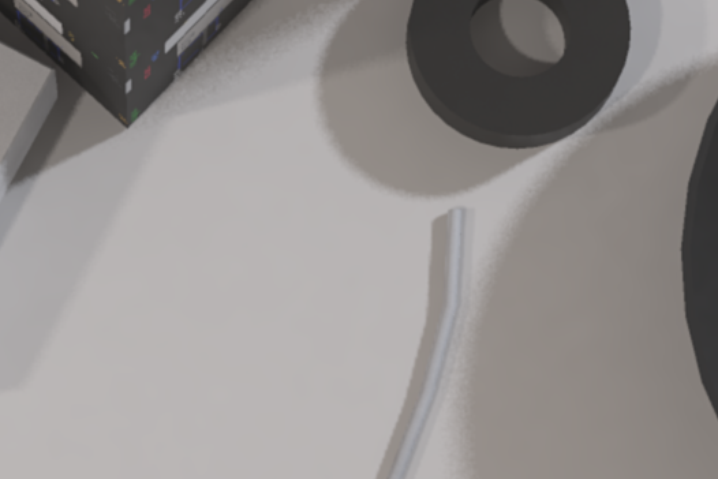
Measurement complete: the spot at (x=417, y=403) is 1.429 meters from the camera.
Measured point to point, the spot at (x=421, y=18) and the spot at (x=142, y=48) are 0.133 meters apart.
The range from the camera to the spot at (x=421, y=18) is 1.439 meters.
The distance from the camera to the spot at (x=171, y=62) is 1.417 meters.
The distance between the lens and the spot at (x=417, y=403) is 1.429 meters.
